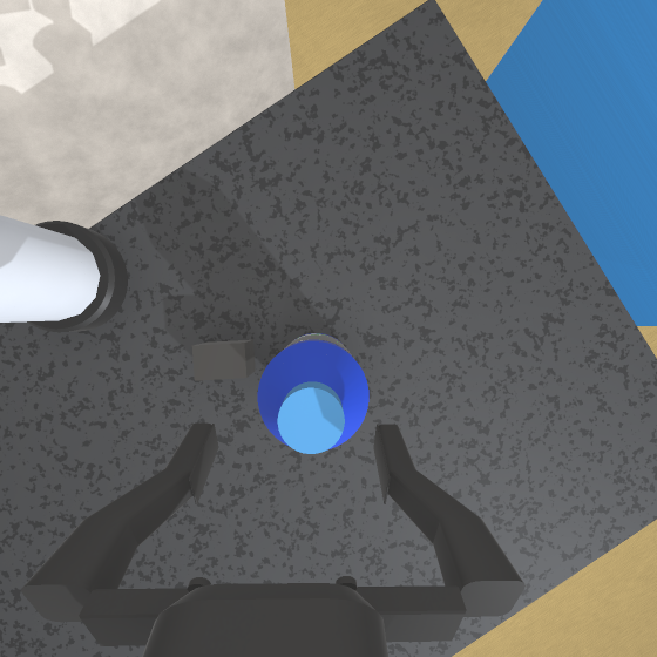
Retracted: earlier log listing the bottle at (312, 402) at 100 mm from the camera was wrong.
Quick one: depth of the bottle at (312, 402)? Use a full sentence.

The bottle at (312, 402) sits 137 mm from the camera.

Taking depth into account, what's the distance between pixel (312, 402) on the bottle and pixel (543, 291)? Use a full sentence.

A string stretched from pixel (312, 402) on the bottle to pixel (543, 291) would measure 252 mm.

